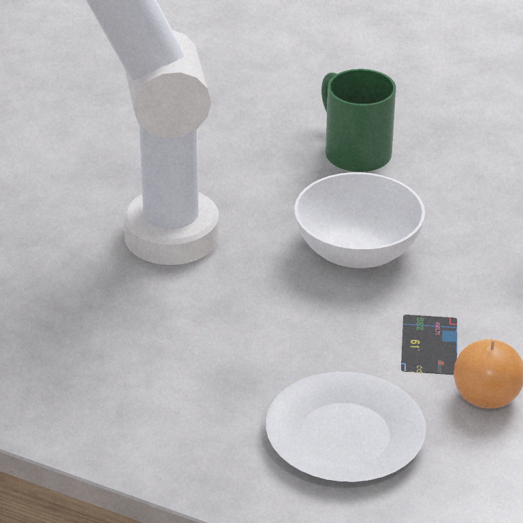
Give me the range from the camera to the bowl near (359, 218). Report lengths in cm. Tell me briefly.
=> Close to 189 centimeters.
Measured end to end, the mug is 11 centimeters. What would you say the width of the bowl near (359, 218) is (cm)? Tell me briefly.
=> 13 centimeters wide.
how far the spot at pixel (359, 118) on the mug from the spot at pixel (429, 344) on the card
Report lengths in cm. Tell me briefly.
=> Straight line: 30 centimeters.
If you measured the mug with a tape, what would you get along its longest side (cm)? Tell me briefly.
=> It's 11 centimeters, as stated.
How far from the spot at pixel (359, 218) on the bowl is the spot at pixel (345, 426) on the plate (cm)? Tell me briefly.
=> It comes to 30 centimeters.
